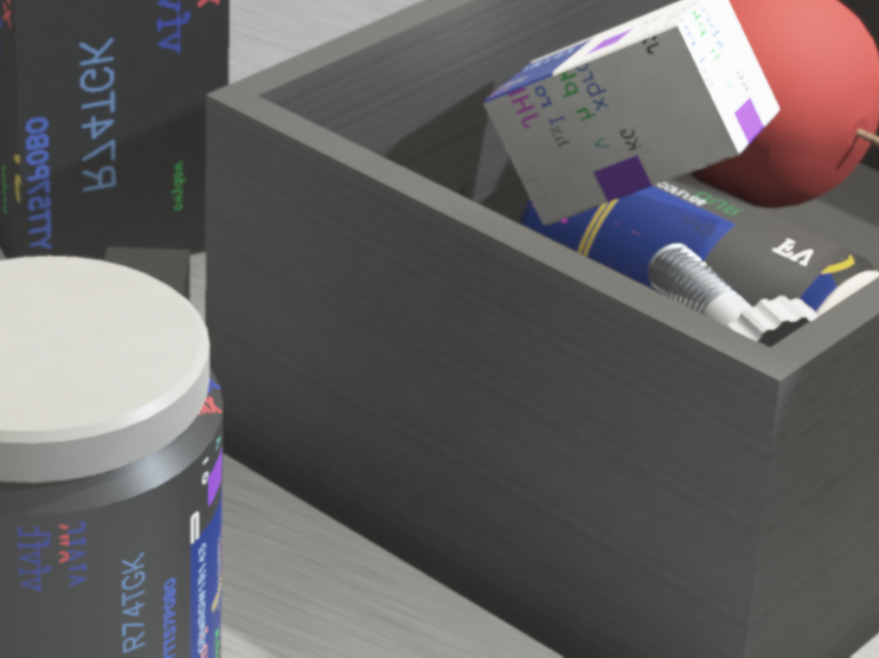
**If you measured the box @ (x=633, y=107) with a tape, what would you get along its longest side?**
0.079 metres end to end.

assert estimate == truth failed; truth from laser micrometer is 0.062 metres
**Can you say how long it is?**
0.062 metres, as you mentioned.

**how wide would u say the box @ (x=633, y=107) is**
0.039 metres wide.

